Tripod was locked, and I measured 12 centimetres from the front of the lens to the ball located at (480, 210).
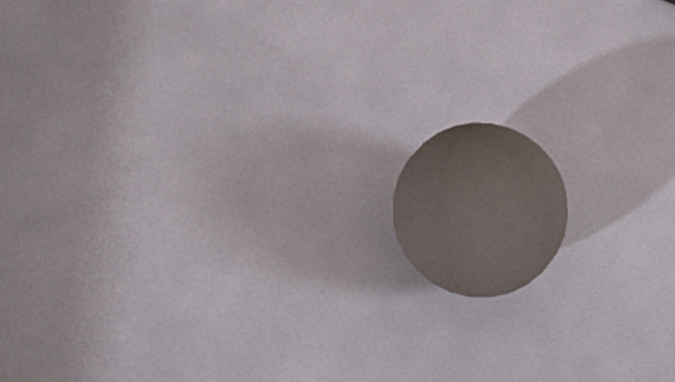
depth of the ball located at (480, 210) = 12 centimetres
